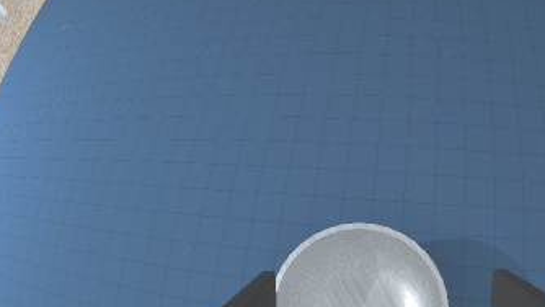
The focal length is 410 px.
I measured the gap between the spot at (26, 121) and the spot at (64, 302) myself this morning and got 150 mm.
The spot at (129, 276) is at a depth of 200 mm.
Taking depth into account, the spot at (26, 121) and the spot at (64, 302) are 150 mm apart.
